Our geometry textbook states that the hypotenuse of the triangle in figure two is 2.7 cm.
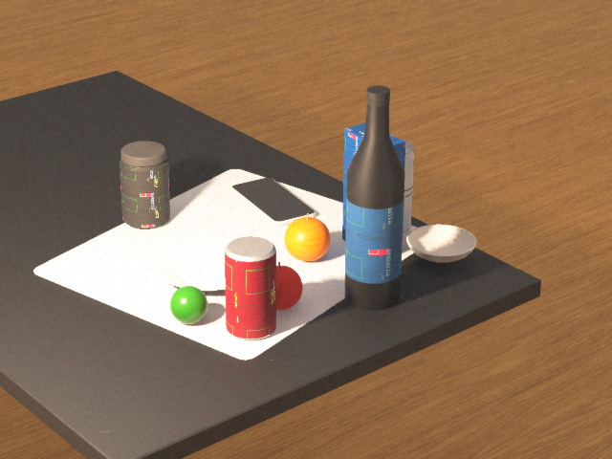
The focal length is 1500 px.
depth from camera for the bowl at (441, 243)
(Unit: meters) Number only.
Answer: 2.19
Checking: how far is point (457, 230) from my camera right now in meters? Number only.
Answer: 2.19
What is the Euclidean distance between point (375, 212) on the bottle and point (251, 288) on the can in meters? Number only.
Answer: 0.19
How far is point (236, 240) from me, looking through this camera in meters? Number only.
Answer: 1.93
